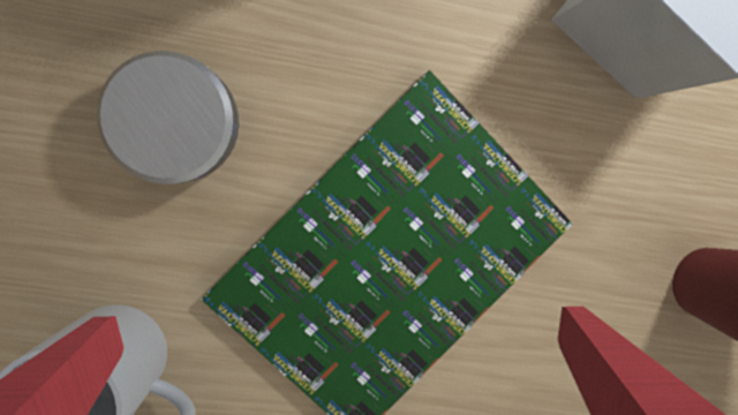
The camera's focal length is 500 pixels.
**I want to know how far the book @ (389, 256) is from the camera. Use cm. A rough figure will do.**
37

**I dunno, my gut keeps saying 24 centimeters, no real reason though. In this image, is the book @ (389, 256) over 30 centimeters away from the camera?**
Yes

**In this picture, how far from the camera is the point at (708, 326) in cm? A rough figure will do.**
41

